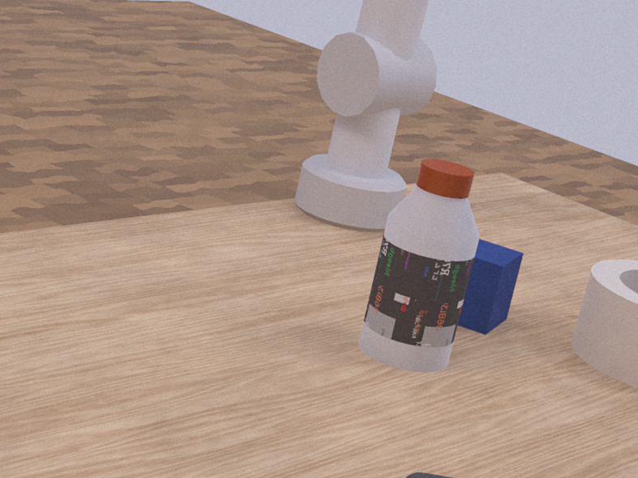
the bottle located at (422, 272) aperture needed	5cm
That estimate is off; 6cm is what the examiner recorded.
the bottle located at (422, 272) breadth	6cm
